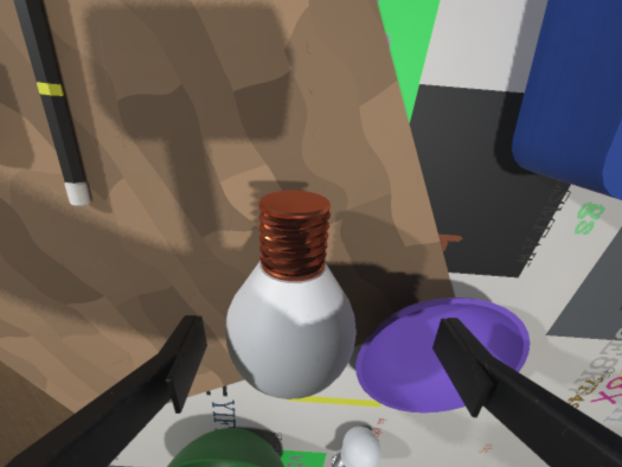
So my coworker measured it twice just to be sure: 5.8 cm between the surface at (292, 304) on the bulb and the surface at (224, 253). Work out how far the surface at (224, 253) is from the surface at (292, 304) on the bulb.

5.8 cm

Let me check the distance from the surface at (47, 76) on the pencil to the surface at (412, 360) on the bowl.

21.9 cm

